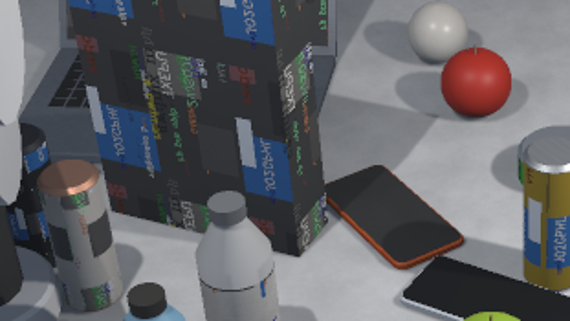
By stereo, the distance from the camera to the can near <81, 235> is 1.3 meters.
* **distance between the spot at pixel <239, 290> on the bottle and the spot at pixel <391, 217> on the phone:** 0.25 meters
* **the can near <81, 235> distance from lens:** 1.3 meters
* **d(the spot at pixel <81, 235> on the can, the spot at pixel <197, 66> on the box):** 0.17 meters
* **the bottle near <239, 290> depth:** 1.22 meters
